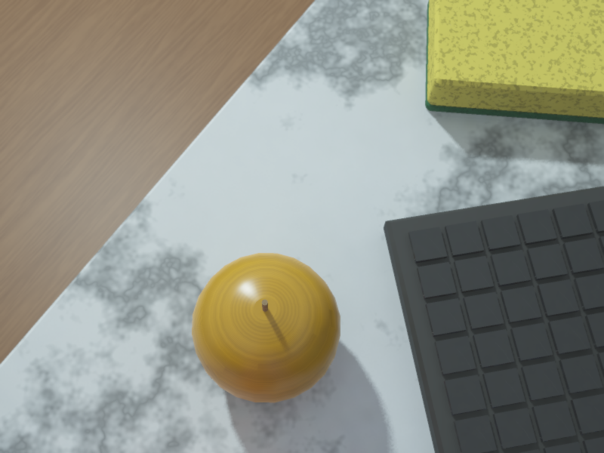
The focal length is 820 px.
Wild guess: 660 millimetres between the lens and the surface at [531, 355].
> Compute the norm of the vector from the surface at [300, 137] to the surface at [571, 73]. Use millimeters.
147 millimetres
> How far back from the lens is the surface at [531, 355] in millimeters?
391 millimetres
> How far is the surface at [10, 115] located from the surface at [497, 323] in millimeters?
1084 millimetres
